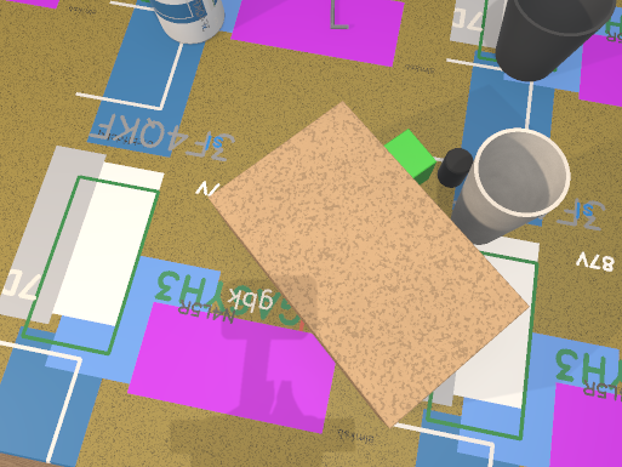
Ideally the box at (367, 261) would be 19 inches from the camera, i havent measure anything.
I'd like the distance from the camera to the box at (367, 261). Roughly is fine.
14 inches
